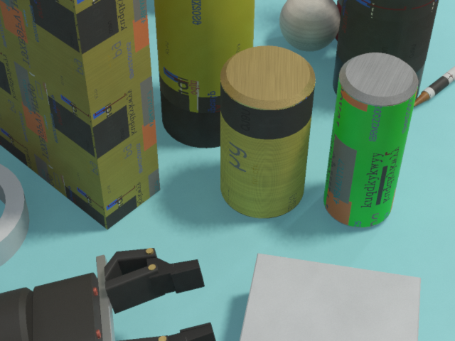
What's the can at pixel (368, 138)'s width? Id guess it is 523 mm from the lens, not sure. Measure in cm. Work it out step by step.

Depth ≈ 62.9 cm
Opposite edges: (331, 135), (404, 145)
Span in the image = √((404 − 331)² + (145 − 135)²) = 74 px
Focal length ≈ 900 px
Physical span = depth × span in the image / focal length = 62.9 × 74 / 900 = 5.2 cm
